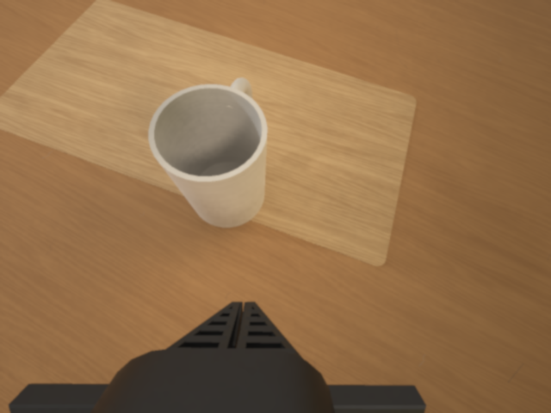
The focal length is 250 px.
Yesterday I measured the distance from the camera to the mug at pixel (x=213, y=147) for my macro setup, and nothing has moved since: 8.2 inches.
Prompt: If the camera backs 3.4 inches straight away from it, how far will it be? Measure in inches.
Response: 11.6

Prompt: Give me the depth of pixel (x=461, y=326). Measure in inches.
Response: 7.9

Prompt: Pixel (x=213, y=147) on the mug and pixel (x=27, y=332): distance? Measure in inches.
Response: 7.7

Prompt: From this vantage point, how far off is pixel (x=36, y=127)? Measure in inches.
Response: 9.4

